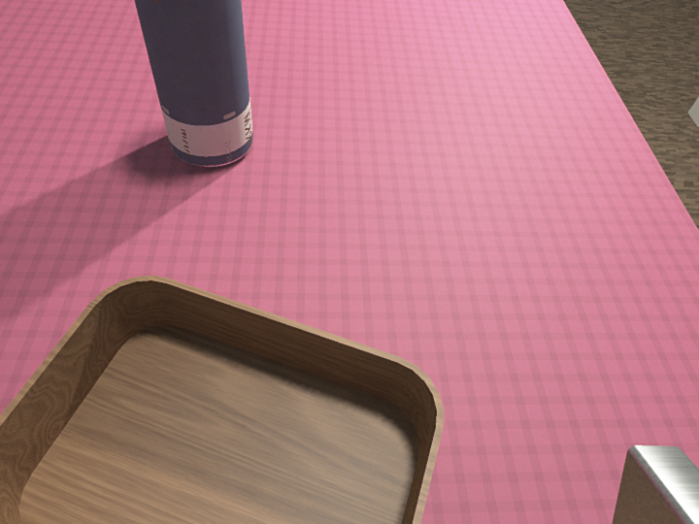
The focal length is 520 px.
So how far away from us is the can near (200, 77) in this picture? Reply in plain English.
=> About 27.8 centimetres.
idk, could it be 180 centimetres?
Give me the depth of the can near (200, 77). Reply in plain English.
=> Its depth is about 27.8 centimetres.
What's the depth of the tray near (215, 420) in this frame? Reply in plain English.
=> I'd estimate 23.1 centimetres.
